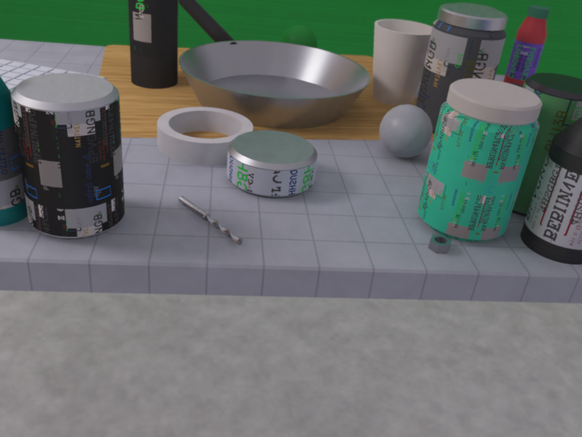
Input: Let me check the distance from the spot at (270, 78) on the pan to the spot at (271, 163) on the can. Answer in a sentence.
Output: The distance is about 34 cm.
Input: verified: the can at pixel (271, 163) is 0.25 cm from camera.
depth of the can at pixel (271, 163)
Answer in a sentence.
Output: I think there's been a mix-up: it looks like 53 cm, not 0.25 cm.
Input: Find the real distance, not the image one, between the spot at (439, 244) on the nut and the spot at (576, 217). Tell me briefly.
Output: Somewhere around 11 cm.
